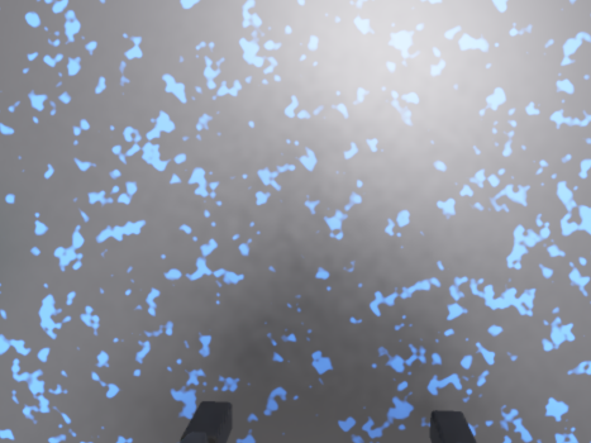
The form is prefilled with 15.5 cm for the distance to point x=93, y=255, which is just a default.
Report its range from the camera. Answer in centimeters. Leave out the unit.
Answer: 18.1
